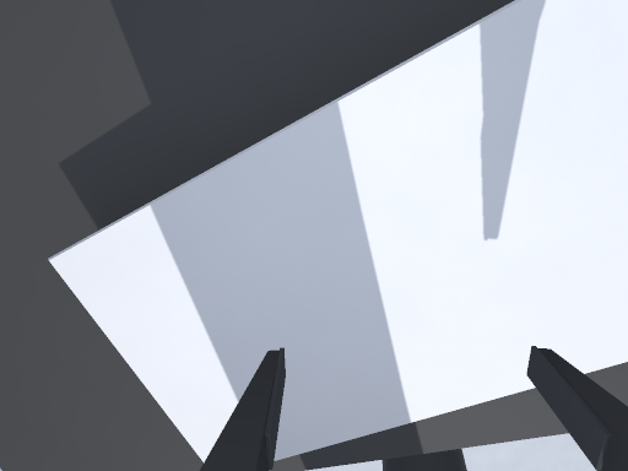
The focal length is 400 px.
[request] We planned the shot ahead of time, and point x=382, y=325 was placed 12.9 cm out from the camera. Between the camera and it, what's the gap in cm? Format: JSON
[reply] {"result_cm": 12.9}
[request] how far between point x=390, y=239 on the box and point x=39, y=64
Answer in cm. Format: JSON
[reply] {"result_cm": 13.8}
